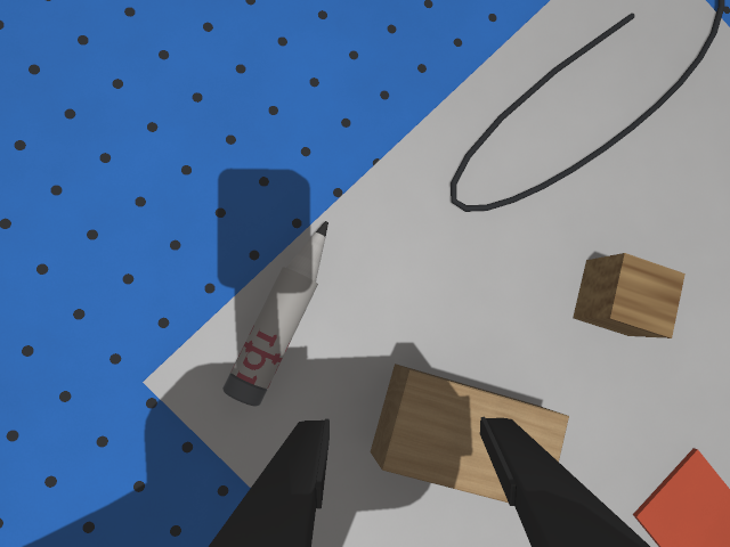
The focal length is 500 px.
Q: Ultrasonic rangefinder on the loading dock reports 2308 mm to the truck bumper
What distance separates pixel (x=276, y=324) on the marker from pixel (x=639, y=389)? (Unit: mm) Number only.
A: 194
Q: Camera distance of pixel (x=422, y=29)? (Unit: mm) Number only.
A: 263
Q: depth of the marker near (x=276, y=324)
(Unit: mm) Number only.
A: 217
